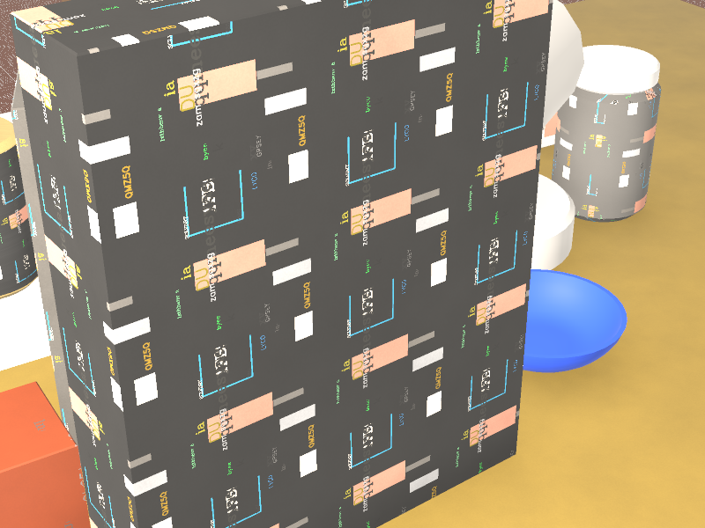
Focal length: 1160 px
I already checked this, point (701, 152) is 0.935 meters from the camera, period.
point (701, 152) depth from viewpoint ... 0.935 meters.
